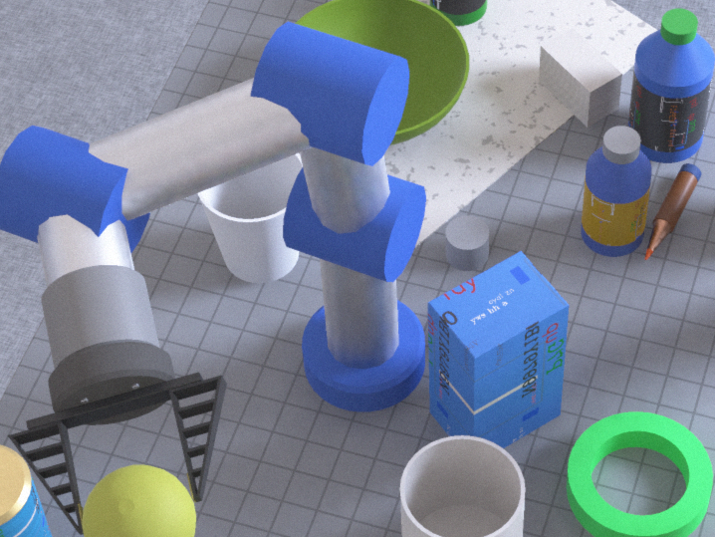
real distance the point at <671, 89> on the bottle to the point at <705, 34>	1.43 metres.
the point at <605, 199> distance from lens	1.61 metres.
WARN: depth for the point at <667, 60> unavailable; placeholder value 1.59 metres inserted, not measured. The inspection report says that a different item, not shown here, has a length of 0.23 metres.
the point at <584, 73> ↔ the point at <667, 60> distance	0.11 metres.
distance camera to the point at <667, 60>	1.64 metres.
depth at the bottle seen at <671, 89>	1.65 metres.
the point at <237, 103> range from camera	1.3 metres.
